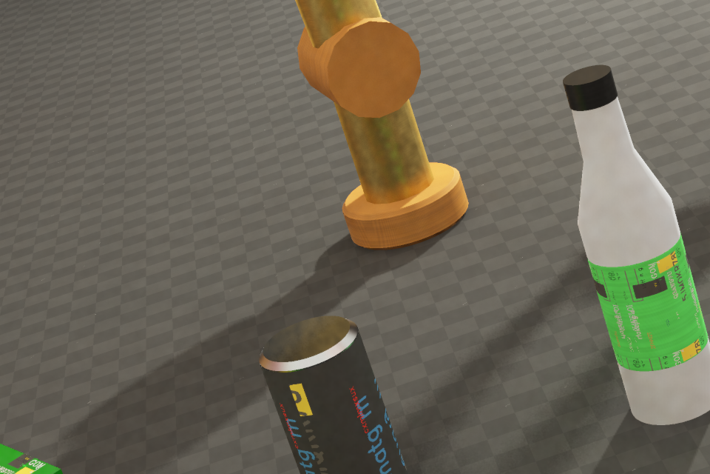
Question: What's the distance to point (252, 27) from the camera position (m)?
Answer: 2.411 m

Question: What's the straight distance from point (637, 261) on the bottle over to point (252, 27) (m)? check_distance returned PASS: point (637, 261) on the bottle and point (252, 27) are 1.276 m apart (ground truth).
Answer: 1.276 m

